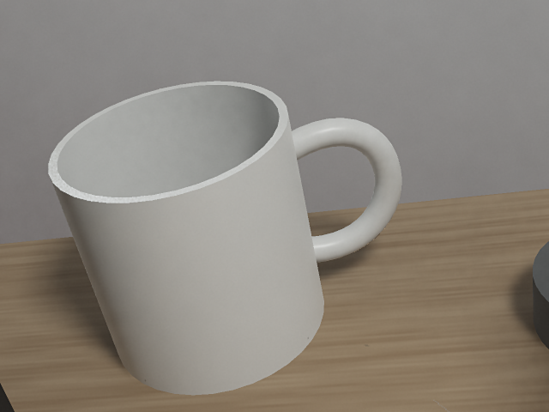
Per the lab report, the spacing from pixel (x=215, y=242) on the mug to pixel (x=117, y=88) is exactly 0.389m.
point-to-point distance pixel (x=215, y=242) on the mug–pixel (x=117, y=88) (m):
0.389
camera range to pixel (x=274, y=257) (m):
0.229
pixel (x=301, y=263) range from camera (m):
0.242
